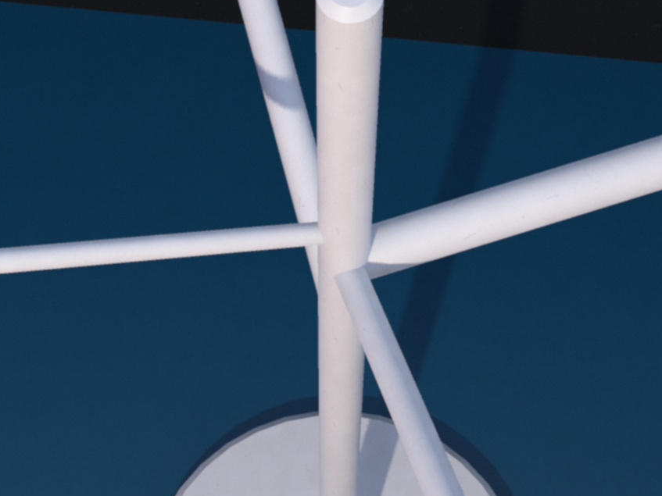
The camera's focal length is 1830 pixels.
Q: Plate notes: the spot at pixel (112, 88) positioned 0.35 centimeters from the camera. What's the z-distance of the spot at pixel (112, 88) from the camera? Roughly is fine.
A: That 0.35 centimeters doesn't fit this picture. I'd estimate 80 centimeters.
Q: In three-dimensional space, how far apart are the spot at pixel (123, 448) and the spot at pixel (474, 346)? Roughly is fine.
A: around 15 centimeters
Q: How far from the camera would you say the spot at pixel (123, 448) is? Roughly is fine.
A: around 73 centimeters
